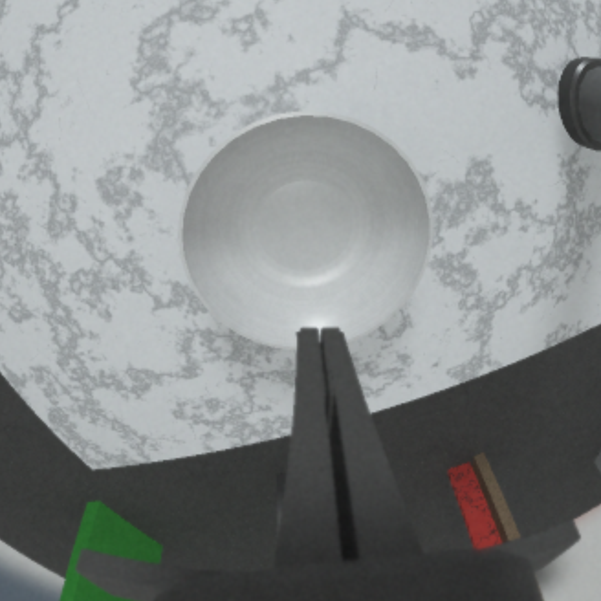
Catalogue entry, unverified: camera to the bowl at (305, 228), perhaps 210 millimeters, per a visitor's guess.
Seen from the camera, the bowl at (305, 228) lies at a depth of 279 millimeters.
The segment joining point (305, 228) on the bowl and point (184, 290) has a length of 118 millimeters.
